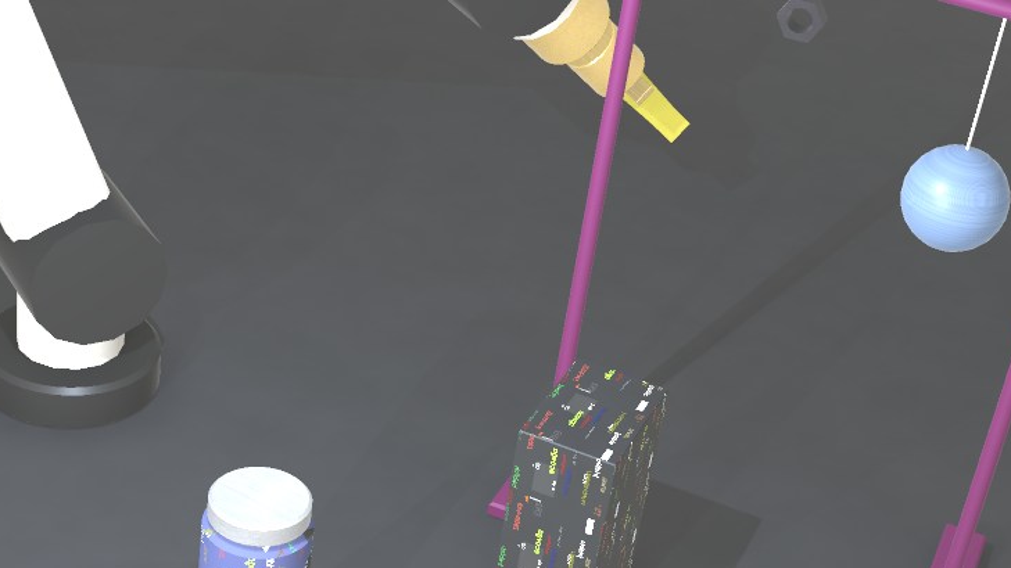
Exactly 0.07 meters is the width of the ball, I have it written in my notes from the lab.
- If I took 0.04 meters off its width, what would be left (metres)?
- 0.03 meters
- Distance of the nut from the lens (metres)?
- 1.31 meters
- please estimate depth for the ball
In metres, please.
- 1.3 meters
